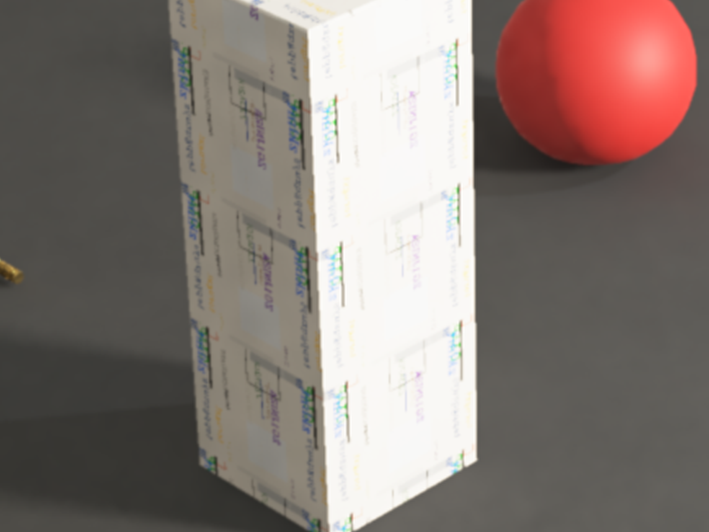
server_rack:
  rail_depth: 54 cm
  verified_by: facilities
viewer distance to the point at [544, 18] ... 117.1 cm.
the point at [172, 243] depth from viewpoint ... 116.2 cm.
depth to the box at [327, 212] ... 93.2 cm.
